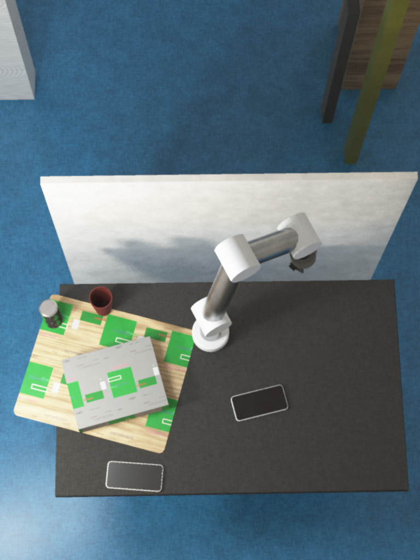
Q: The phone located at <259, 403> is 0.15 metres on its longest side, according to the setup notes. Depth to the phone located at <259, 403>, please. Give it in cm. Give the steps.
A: Physical span = 15.0 cm (your figure)
Edges: (233, 409), (285, 396)
Span in pixels = sqrt((285 - 233)^2 + (409 - 396)^2) = 54 px
Focal length: about 1160 px
Depth = focal length * physical span / span in pixels = 1160 * 15.0 / 54 = 322.2 cm
